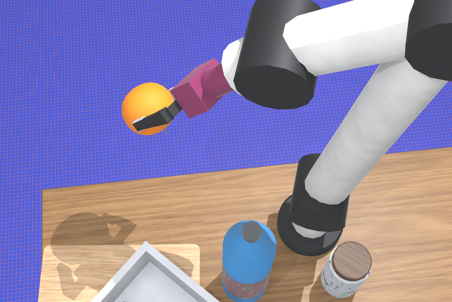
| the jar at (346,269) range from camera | 115.6 centimeters. |
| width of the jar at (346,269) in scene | 7.2 centimeters. |
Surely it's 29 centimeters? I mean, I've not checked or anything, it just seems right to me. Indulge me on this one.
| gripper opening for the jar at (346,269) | 7.2 centimeters. |
